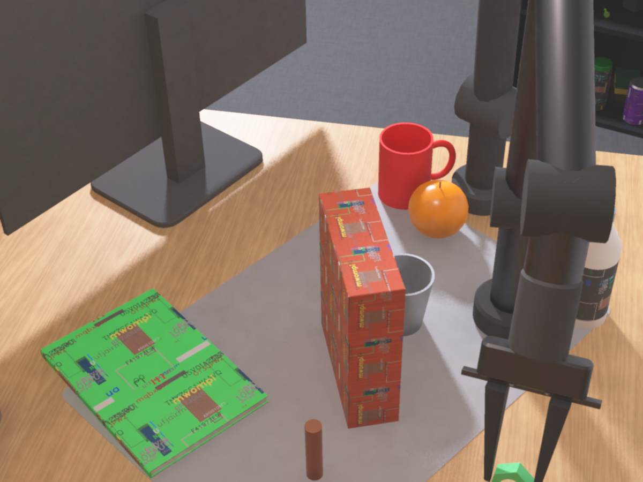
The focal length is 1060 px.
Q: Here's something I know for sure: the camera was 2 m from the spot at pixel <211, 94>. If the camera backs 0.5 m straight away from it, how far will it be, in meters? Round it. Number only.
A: 2.5
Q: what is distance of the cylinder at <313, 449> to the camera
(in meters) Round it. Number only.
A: 1.44
